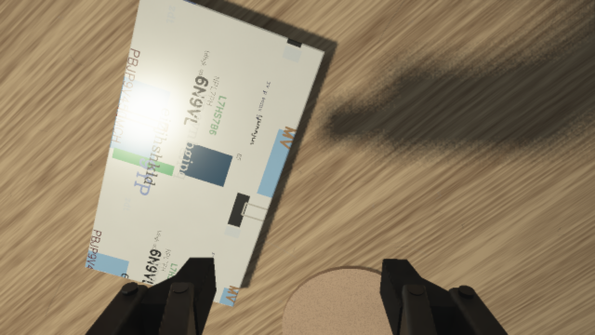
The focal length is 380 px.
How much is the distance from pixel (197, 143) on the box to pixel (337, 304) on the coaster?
16.6 cm

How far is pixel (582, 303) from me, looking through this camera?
30.7 cm

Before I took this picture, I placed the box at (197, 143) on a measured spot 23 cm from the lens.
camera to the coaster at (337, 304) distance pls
29.3 cm

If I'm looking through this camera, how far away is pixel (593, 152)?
26.3 cm

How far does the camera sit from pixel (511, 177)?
26.7 cm

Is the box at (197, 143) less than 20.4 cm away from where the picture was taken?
no

